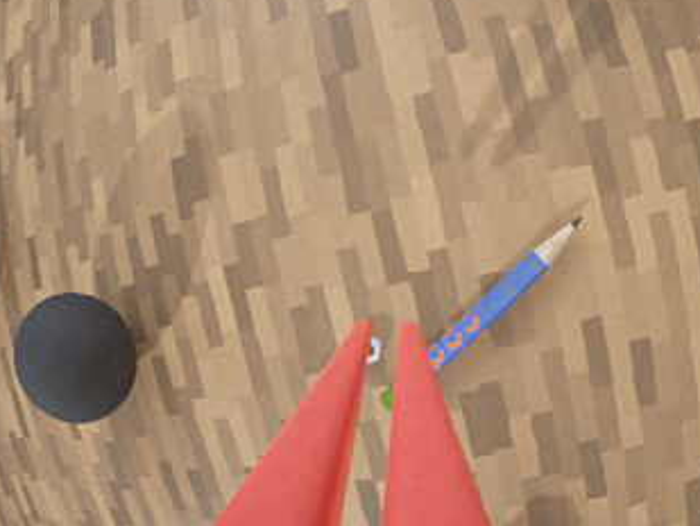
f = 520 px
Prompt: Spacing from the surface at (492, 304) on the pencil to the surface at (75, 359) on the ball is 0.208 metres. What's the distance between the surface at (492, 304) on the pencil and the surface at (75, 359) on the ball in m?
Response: 0.208

